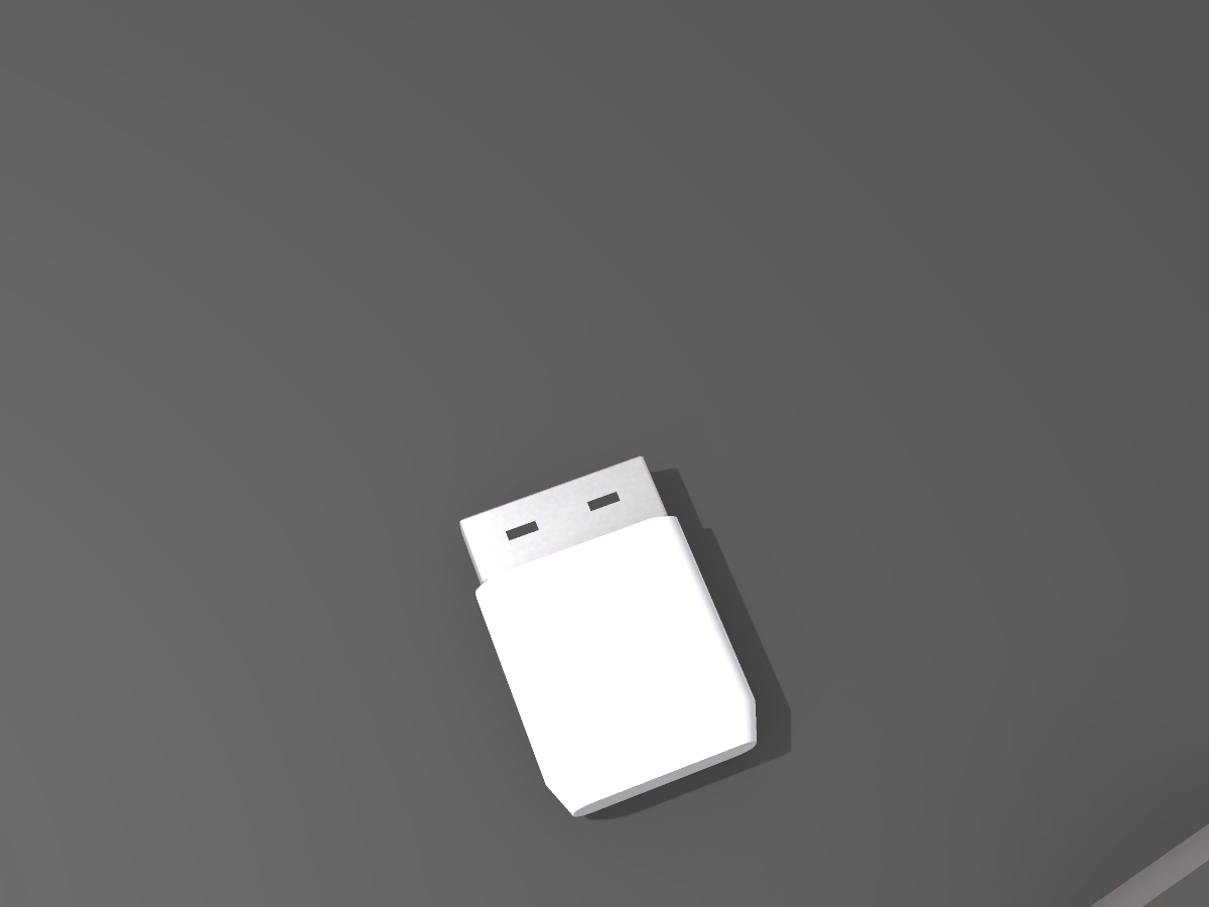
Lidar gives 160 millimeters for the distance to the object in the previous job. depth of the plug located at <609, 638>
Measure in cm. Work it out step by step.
Real span ≈ 3.5 cm
Endpoints: (504, 674), (710, 597)
Apparent span = √((710 - 504)² + (674 - 597)²) = 220 px
Focal length ≈ 1570 px
Distance from the camera = focal length · real span / apparent span = 1570 · 3.5 / 220 = 25.0 cm
